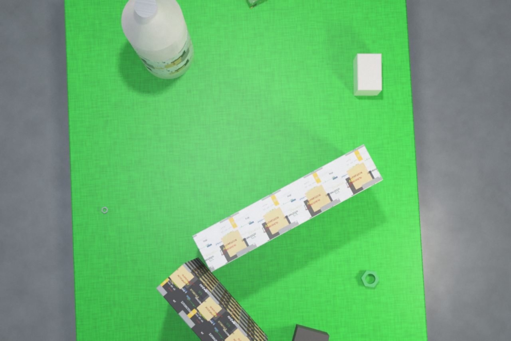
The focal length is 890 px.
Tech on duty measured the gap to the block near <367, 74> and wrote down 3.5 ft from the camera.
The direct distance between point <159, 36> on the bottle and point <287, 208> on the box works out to 0.7 ft.
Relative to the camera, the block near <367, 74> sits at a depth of 3.5 ft.
